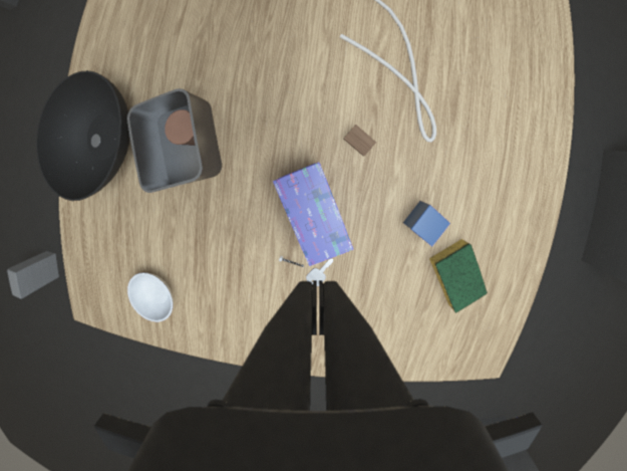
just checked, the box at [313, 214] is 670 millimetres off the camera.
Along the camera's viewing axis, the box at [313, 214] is 670 millimetres out.
